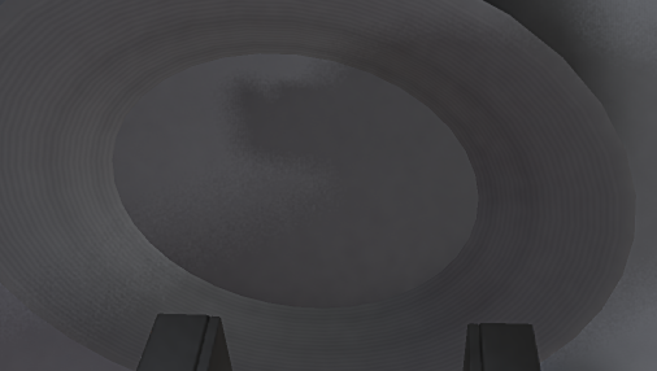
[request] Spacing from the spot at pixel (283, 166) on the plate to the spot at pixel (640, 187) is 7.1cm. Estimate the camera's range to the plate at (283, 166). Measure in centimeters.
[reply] 15.9cm.
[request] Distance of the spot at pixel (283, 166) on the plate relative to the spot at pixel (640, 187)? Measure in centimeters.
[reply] 7.1cm.
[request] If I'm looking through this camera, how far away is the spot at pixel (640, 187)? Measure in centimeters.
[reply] 15.6cm.
